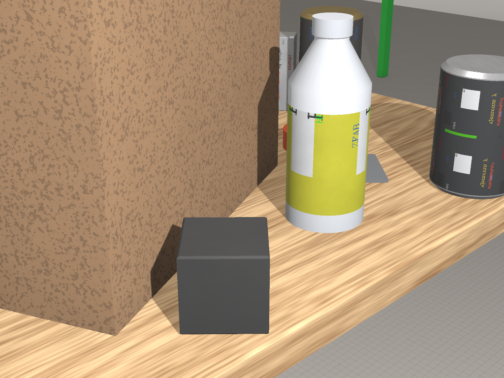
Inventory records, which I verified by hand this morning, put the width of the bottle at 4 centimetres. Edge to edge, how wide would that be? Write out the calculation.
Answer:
True span ≈ 4.0 cm, as given
There's nothing to calculate: the width is 4.0 cm.
